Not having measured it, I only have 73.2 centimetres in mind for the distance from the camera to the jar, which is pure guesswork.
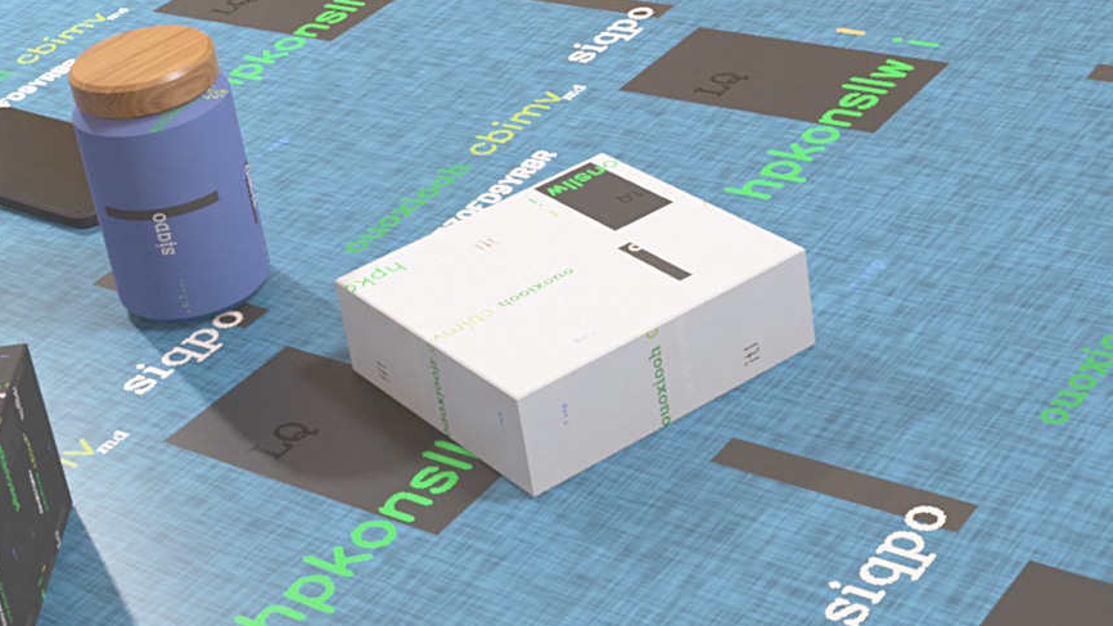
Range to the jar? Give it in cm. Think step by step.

Physical size ≈ 6.4 cm
Edge pixels: (92, 194), (246, 155)
Size in the image = sqrt((246 - 92)^2 + (194 - 155)^2) = 159 px
Focal length ≈ 2220 px
Depth = focal length * physical size / size in the image = 2220 * 6.4 / 159 = 89.4 cm
